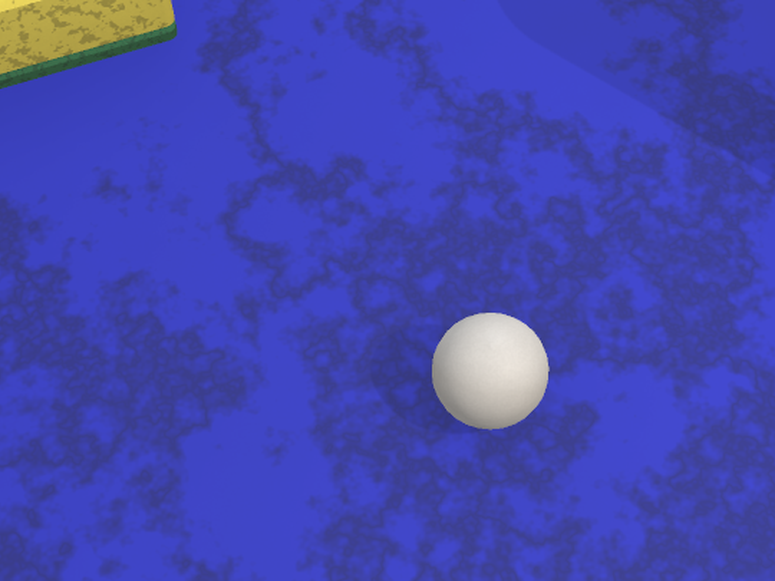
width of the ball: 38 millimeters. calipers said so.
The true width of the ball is 38 millimeters.
